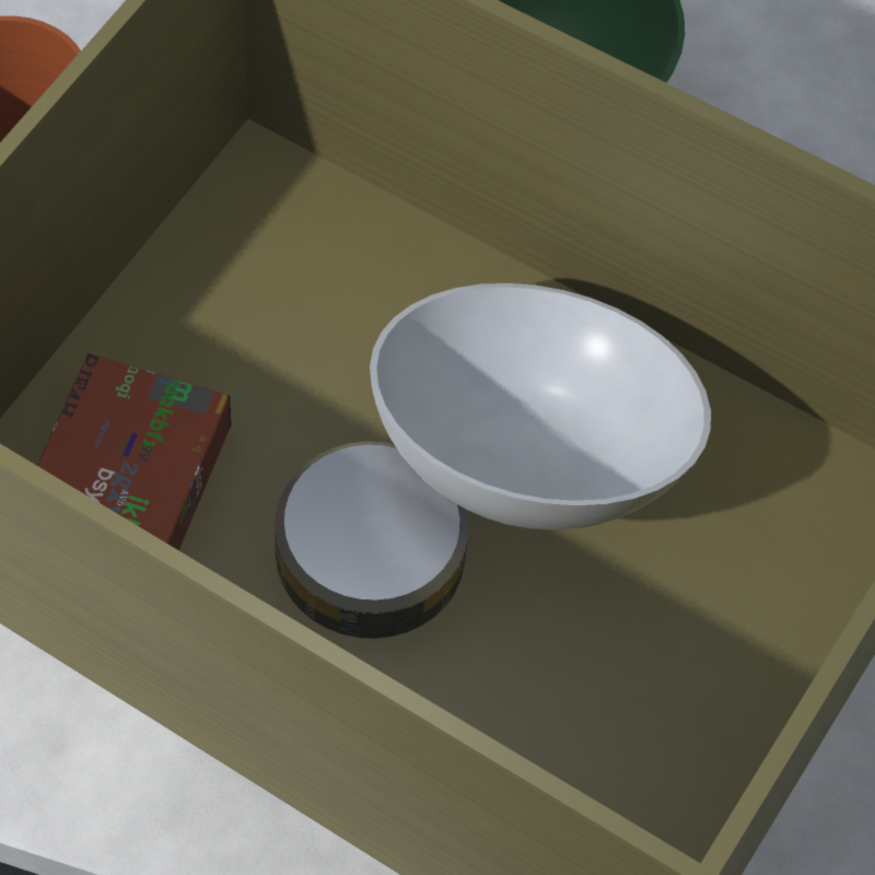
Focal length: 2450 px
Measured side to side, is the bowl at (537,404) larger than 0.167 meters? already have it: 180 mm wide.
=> yes
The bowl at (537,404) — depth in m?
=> approx. 1.377 meters
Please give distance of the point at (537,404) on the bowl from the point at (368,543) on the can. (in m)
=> approx. 0.143 meters
